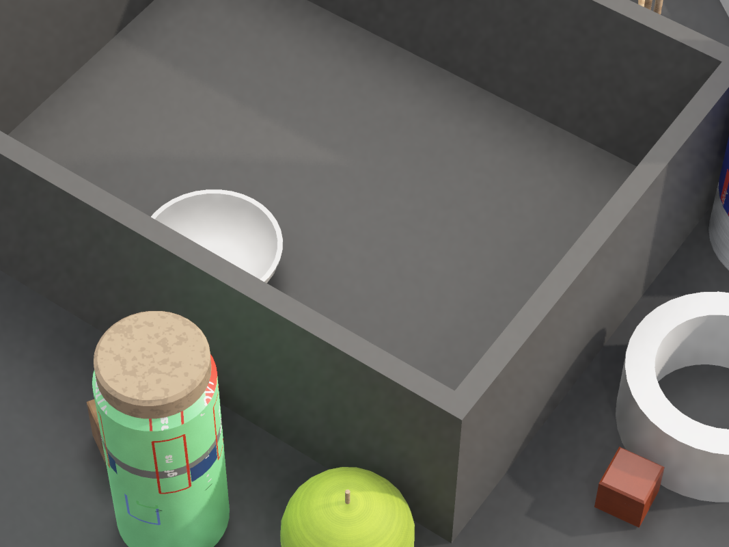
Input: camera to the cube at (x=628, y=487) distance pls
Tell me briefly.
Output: The cube at (x=628, y=487) sits about 1048 mm away.
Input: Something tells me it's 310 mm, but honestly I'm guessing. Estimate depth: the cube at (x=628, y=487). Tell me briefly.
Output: Looks like 1048 mm.
